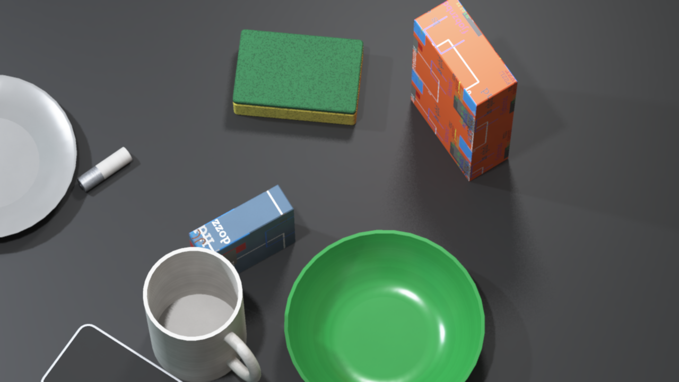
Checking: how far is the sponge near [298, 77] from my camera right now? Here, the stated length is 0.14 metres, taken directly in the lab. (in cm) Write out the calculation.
Actual size: about 14.0 cm (your figure)
Edges: (236, 71), (360, 82)
Size in the image = sqrt((360 - 236)^2 + (82 - 71)^2) = 124 px
Focal length: about 3010 px
Depth = focal length * actual size / size in the image = 3010 * 14.0 / 124 = 339.8 cm
